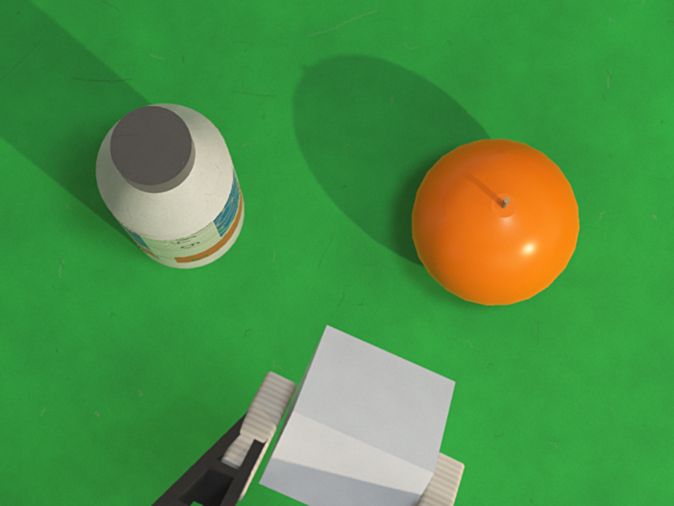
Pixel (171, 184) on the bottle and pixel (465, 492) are 8 inches apart.
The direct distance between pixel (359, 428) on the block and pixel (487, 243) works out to 8 inches.
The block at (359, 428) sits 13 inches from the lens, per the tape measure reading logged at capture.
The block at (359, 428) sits 13 inches from the camera.
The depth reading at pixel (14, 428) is 21 inches.
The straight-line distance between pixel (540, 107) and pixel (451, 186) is 3 inches.
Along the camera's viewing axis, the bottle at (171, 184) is 18 inches out.
